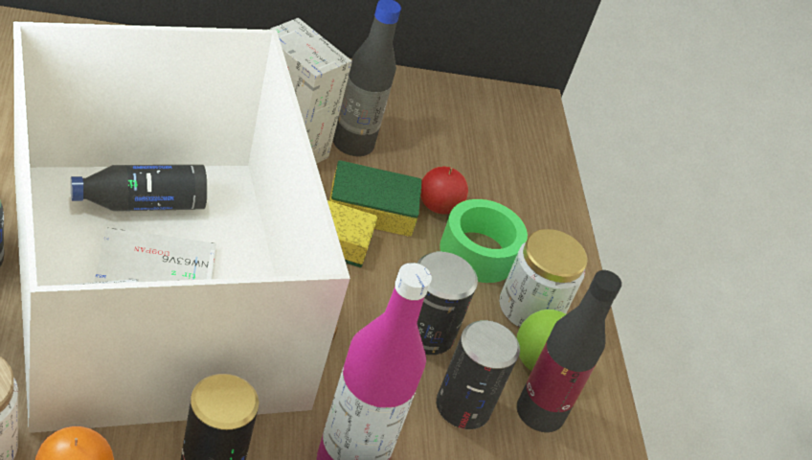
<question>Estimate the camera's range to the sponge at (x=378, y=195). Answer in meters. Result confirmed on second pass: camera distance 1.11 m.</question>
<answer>1.11 m</answer>
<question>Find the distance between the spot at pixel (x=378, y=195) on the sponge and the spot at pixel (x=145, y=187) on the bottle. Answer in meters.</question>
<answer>Approximately 0.22 m</answer>
